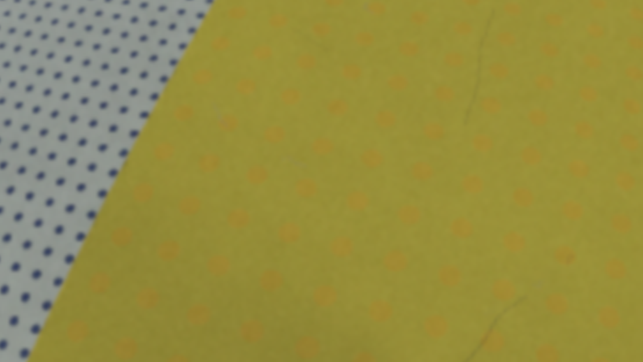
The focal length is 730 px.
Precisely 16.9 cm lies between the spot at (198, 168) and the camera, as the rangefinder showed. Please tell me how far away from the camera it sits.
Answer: 16.9 cm
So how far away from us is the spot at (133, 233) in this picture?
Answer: 16 cm
